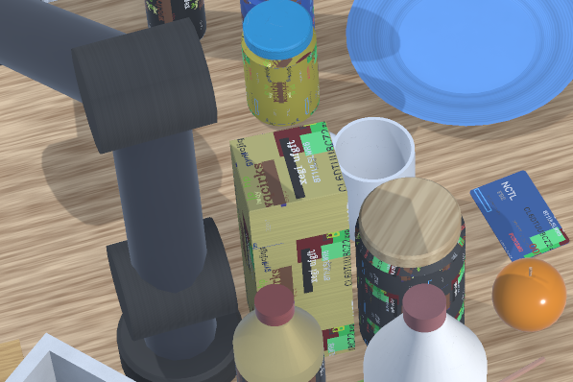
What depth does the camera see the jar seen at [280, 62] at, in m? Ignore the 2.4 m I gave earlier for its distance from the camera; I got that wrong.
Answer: 2.14
